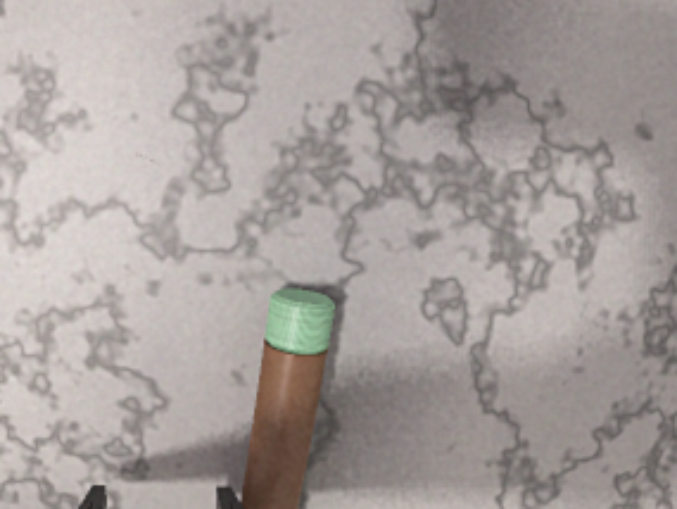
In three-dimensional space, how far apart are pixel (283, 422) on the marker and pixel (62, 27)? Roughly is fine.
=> 10 cm
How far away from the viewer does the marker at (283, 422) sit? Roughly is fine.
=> 13 cm
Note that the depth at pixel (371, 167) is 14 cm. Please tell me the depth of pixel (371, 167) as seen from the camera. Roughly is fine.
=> 14 cm
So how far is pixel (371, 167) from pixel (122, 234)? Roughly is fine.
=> 6 cm
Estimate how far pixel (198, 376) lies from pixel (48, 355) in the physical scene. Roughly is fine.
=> 4 cm
